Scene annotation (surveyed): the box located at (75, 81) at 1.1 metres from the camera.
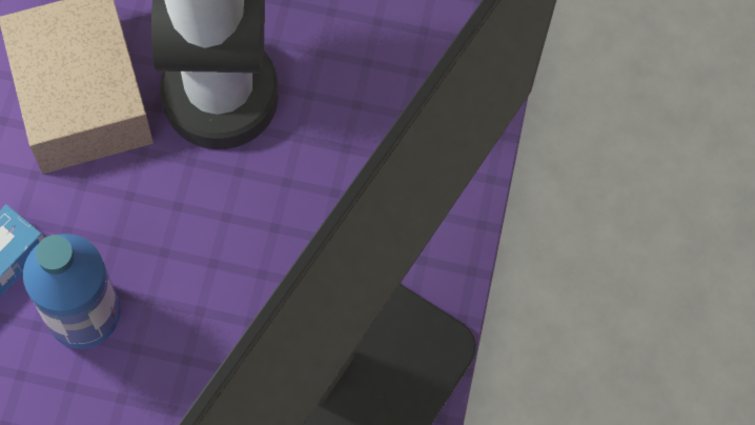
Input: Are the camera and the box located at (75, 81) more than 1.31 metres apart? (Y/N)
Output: N
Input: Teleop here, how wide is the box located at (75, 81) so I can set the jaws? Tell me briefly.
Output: 0.08 metres
